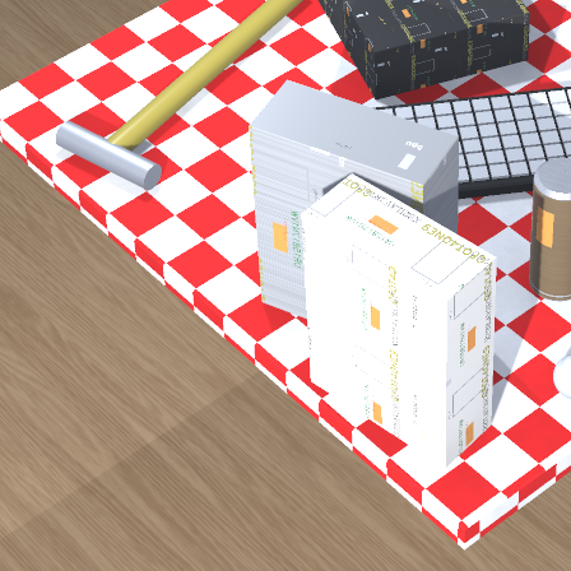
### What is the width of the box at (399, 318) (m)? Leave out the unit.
0.19

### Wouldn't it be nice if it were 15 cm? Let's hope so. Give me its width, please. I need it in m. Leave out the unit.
0.19

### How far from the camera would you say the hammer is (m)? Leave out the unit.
2.13

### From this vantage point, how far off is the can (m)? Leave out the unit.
1.89

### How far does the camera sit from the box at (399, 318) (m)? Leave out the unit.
1.74

